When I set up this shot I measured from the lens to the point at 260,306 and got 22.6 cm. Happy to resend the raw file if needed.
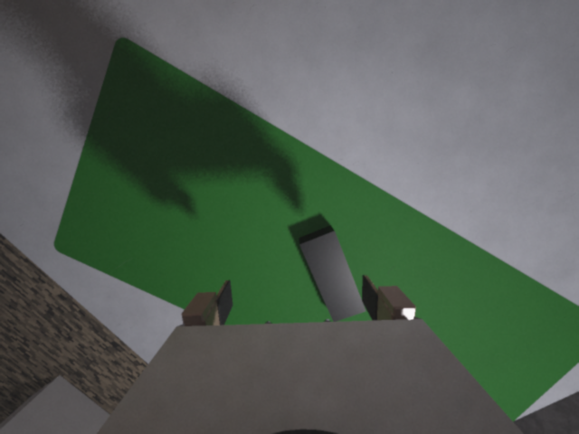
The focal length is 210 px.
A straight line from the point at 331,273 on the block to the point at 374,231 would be 5.8 cm long.
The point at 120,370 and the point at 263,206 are 121.4 cm apart.
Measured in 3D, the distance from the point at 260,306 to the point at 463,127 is 25.2 cm.
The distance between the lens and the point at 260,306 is 22.6 cm.
